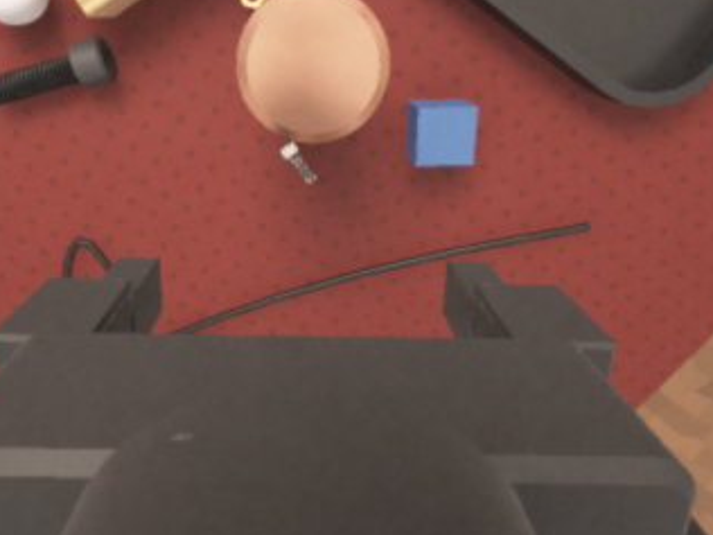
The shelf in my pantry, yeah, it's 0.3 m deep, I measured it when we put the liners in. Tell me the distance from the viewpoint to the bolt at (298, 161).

The distance between the lens and the bolt at (298, 161) is 0.326 m.

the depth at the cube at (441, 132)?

The cube at (441, 132) sits 0.302 m from the camera.

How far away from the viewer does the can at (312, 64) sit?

The can at (312, 64) is at a depth of 0.185 m.

